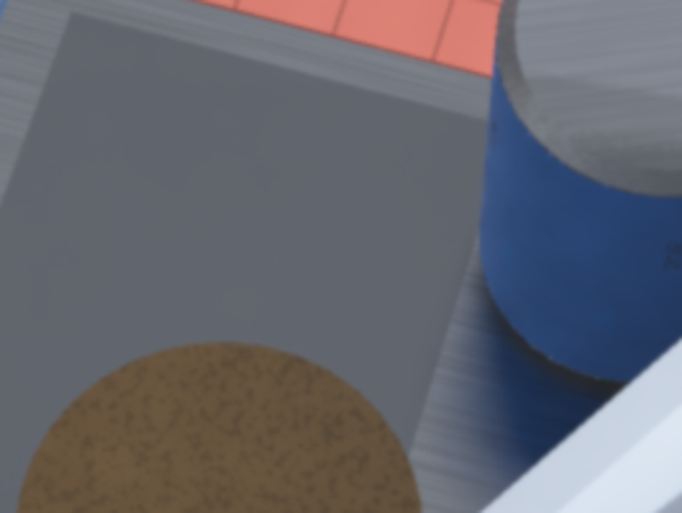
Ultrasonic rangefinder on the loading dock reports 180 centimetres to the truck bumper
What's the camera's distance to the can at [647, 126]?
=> 81.6 centimetres.
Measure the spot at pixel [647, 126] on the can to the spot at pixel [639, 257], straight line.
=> 3.9 centimetres.
